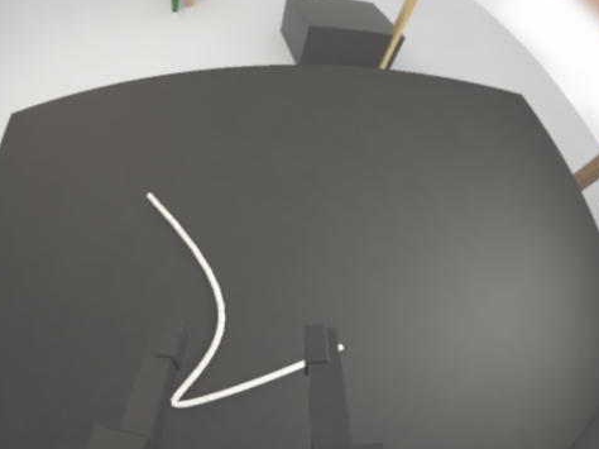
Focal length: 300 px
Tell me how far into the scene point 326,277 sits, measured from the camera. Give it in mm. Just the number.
373
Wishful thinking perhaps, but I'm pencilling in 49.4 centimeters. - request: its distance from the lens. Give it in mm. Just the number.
373
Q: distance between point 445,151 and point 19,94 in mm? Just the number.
2087
